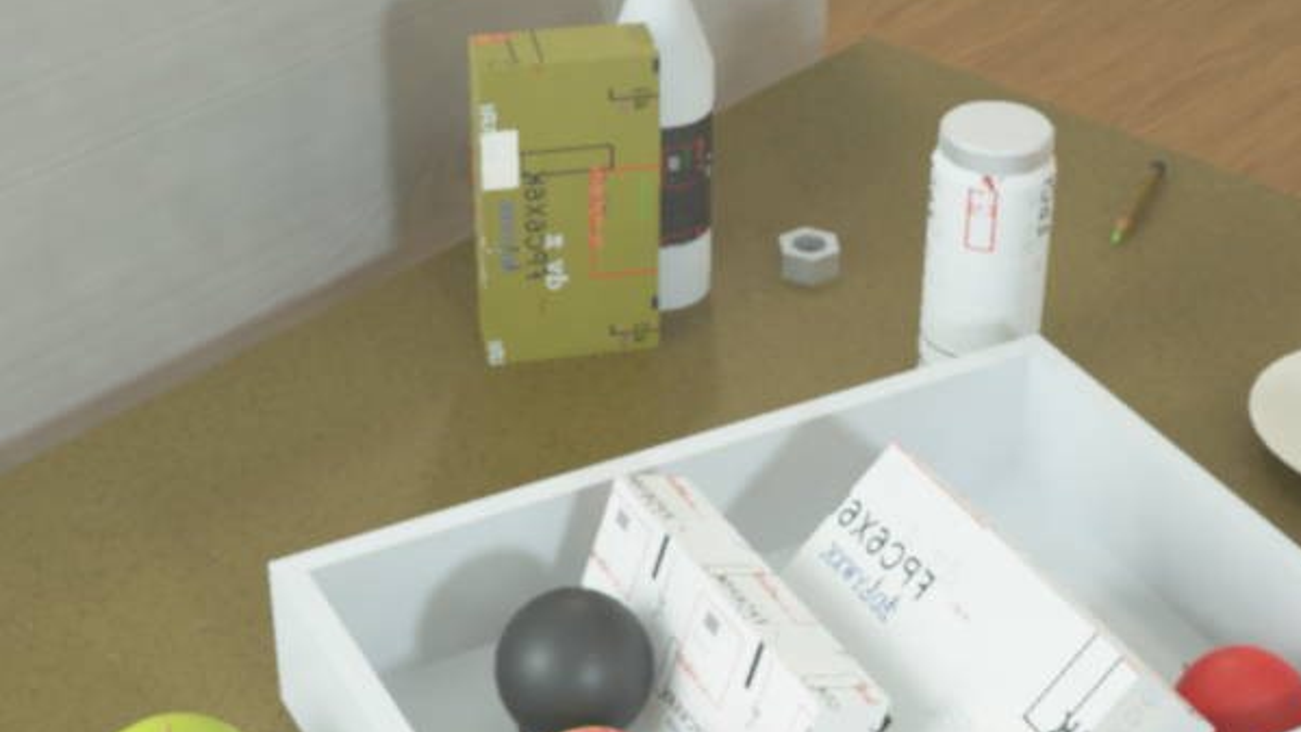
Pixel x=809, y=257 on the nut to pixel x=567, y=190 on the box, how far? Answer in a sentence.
The 3D distance between pixel x=809, y=257 on the nut and pixel x=567, y=190 on the box comes to 17.7 cm.
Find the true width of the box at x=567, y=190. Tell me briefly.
In reality, the box at x=567, y=190 is 9.6 cm wide.
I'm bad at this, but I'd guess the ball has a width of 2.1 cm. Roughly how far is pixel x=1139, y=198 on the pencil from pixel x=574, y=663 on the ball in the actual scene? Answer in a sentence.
The Euclidean distance from pixel x=1139, y=198 on the pencil to pixel x=574, y=663 on the ball measures 61.1 cm.
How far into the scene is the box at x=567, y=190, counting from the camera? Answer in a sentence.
The range from the camera to the box at x=567, y=190 is 128.5 cm.
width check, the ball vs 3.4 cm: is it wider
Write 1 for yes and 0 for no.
1
